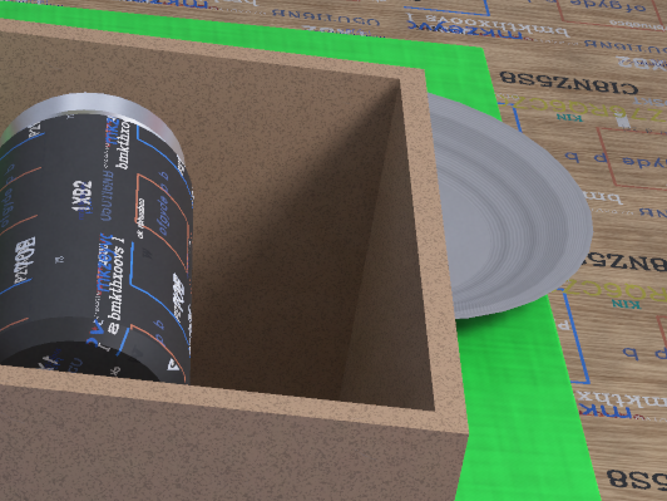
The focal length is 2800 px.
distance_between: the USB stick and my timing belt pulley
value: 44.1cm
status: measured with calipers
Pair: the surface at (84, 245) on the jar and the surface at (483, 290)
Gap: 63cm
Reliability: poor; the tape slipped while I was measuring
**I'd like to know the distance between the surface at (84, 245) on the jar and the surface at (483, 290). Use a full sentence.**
As the crow flies, the surface at (84, 245) on the jar to the surface at (483, 290) is 46.7cm.

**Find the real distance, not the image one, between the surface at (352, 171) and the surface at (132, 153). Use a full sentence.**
The 3D distance between the surface at (352, 171) and the surface at (132, 153) comes to 16.8cm.

